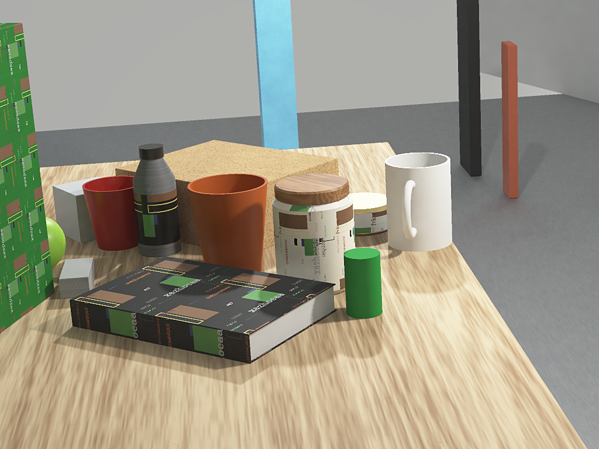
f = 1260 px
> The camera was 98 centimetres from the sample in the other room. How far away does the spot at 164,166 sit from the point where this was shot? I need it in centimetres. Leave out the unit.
151.4
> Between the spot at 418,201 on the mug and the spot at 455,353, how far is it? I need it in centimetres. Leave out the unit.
31.9
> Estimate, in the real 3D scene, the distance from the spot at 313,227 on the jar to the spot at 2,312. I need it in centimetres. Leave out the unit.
33.6
